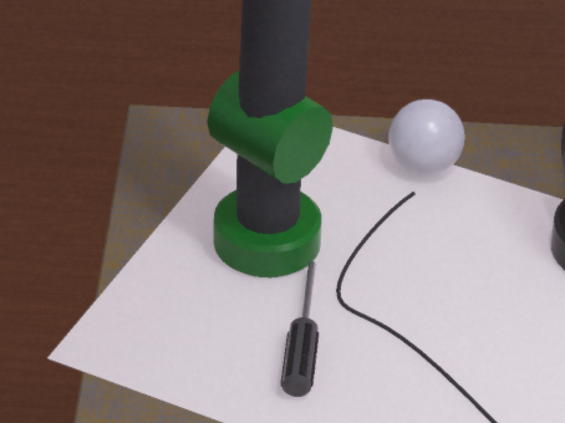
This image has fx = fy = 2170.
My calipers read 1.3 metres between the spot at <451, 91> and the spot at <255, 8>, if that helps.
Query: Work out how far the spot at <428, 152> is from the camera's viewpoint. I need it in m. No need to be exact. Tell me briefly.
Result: 1.5 metres from the camera.
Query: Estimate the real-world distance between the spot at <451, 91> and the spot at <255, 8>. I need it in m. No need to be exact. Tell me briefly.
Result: No need to estimate: it's 1.3 metres.
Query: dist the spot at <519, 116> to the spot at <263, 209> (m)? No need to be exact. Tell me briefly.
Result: It comes to 1.2 metres.
